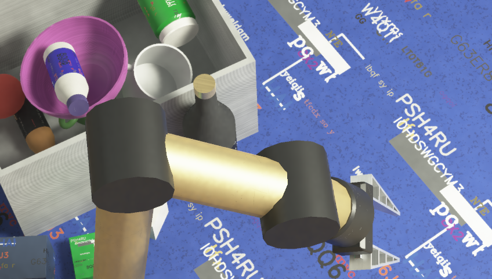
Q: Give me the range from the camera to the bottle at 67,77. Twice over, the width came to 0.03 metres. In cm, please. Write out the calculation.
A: Actual size = 3.0 cm (as stated)
Edge pixels: (53, 84), (83, 73)
Apparent size = sqrt((83 - 53)^2 + (84 - 73)^2) = 32 px
Focal length ≈ 1270 px
Distance from the camera = focal length * actual size / apparent size = 1270 * 3.0 / 32 = 119.1 cm
